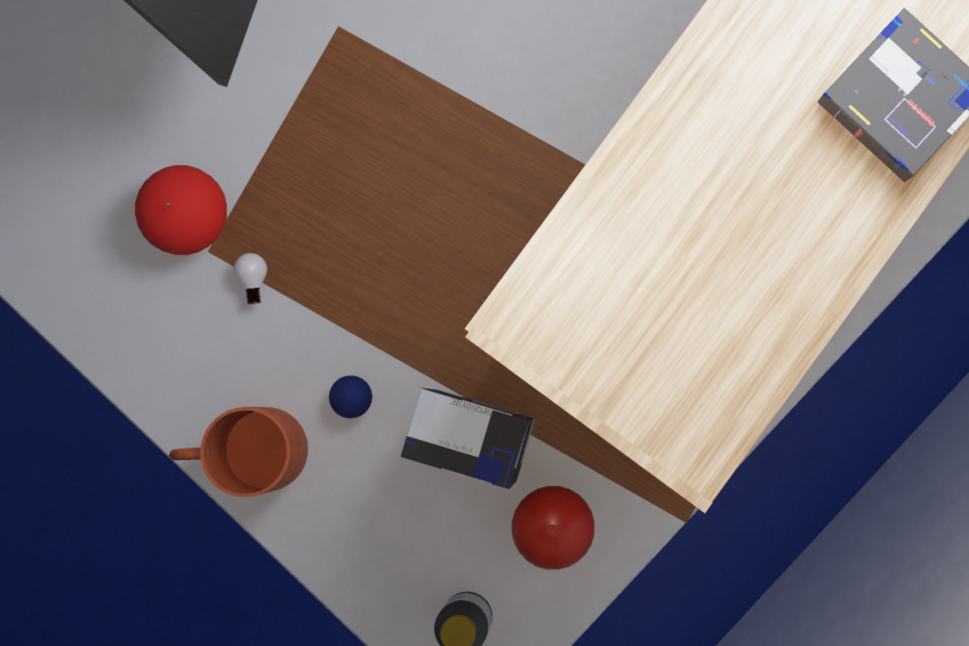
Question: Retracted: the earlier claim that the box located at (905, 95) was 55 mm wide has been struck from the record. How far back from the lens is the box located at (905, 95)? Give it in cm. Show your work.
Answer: Physical size ≈ 7.9 cm
Endpoints: (860, 54), (949, 136)
Size in pixels = √((949 - 860)² + (136 - 54)²) = 121 px
Focal length ≈ 1670 px
Distance = focal length × physical size / size in pixels = 1670 × 7.9 / 121 = 109.0 cm
